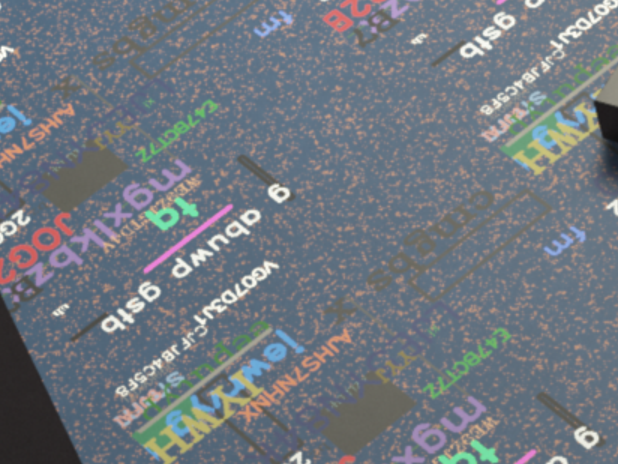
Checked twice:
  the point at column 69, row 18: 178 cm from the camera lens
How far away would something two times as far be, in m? 3.56 m
